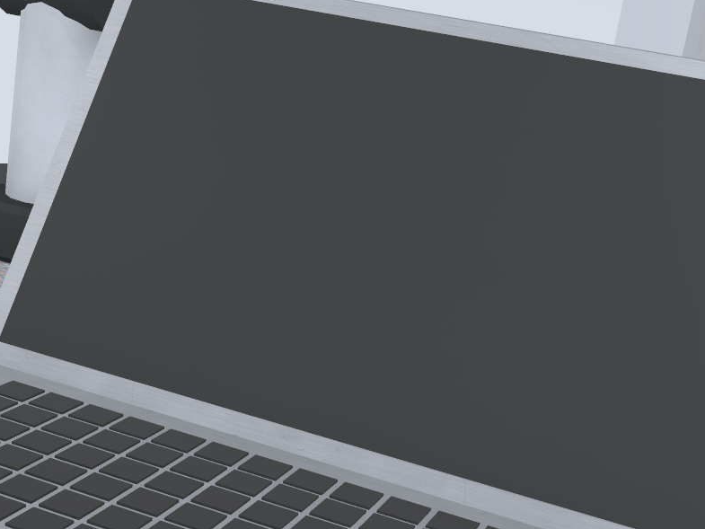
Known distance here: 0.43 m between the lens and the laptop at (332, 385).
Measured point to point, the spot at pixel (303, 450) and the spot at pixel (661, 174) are 0.147 m apart.
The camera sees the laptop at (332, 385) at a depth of 0.43 m.
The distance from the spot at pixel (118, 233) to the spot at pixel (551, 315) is 0.158 m.
